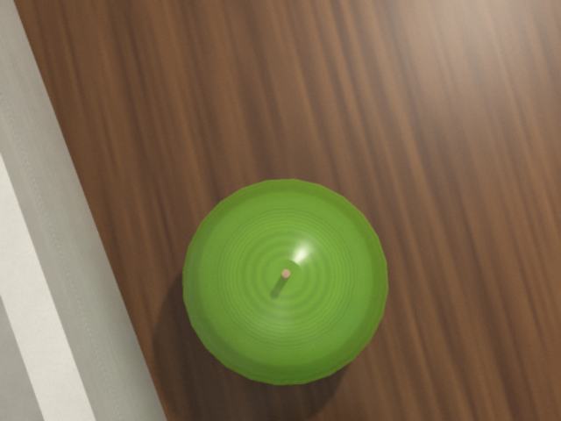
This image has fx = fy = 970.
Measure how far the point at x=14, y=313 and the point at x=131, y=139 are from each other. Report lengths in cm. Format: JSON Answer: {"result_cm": 13.8}
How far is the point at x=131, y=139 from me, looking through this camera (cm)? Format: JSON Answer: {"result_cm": 36.9}
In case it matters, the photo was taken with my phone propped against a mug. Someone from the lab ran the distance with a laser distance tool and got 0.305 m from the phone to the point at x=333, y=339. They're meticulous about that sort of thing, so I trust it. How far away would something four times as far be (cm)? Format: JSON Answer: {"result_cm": 122}
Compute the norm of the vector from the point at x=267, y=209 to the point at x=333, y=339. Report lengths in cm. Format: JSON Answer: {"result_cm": 4.6}
